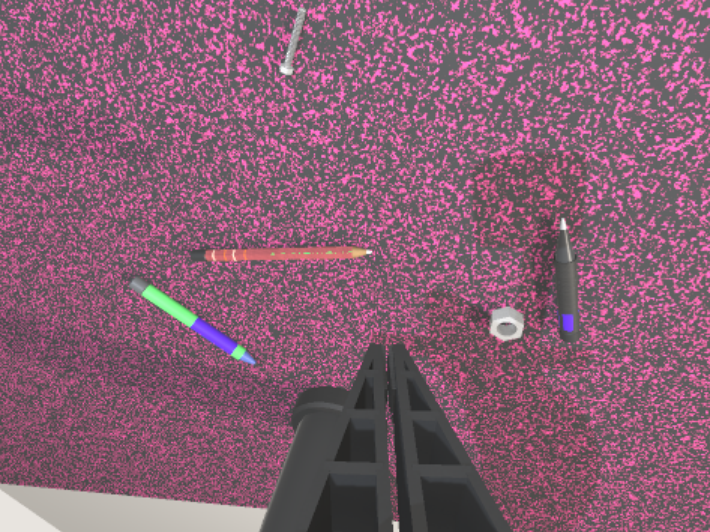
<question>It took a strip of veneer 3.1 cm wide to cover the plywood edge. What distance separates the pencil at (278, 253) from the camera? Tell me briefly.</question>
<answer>It's about 28.5 cm away.</answer>
